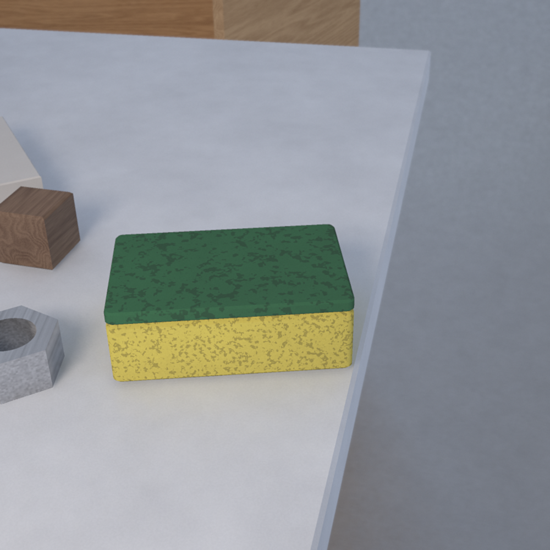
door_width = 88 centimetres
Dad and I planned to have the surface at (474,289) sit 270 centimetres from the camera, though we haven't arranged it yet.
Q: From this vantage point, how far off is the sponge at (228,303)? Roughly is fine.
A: about 36 centimetres
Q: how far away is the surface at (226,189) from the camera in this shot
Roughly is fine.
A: about 53 centimetres
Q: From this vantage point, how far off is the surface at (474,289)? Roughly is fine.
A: about 208 centimetres
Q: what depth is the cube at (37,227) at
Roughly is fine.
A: about 44 centimetres
